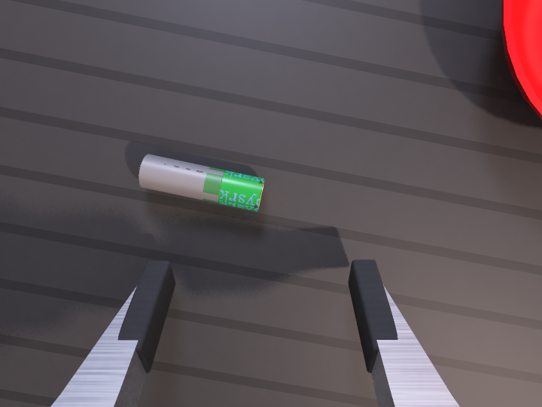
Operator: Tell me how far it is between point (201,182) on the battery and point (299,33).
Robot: A string stretched from point (201,182) on the battery to point (299,33) would measure 78 mm.
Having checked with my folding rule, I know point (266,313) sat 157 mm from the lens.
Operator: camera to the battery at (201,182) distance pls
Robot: Along the camera's viewing axis, the battery at (201,182) is 140 mm out.
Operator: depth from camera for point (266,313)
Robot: The distance from the camera to point (266,313) is 157 mm.
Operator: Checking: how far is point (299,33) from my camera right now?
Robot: Relative to the camera, point (299,33) sits at a depth of 152 mm.
